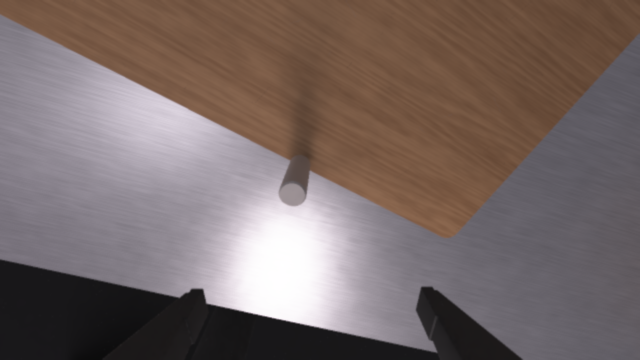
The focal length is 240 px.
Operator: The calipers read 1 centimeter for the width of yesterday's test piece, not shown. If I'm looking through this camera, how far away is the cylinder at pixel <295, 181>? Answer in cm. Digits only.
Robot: 17.9
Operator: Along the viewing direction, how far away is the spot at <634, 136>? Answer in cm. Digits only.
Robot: 23.7
